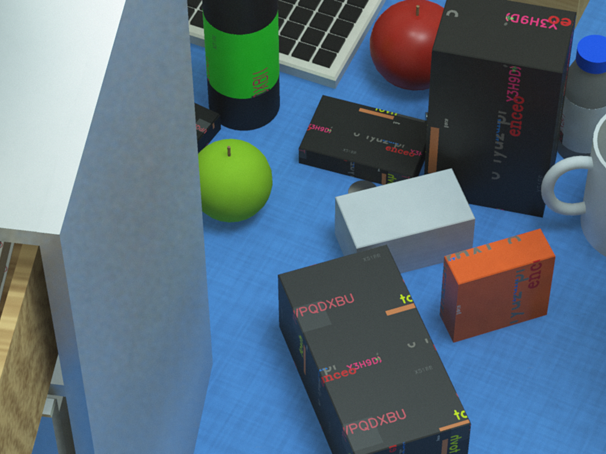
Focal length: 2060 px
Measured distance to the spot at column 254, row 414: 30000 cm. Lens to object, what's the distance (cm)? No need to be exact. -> Roughly 153 cm. The 30000 cm figure must have the wrong number or unit.
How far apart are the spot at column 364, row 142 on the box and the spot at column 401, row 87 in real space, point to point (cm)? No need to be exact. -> 7 cm
